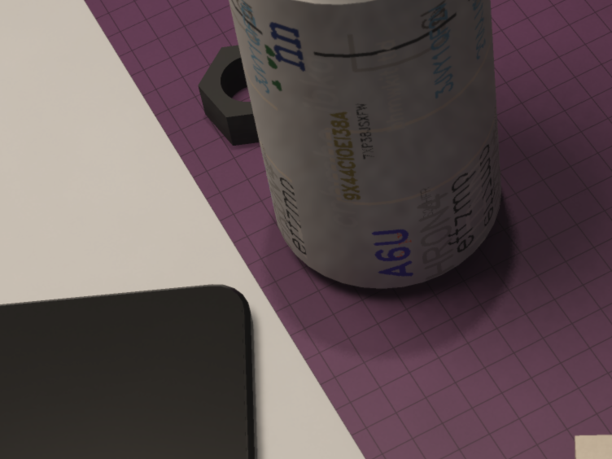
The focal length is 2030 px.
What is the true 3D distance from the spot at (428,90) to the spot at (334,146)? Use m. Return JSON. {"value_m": 0.03}
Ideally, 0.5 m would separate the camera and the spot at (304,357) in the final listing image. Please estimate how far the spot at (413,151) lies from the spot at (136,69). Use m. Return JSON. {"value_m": 0.13}
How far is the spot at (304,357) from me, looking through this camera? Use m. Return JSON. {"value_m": 0.54}
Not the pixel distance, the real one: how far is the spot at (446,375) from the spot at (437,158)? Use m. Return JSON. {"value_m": 0.06}
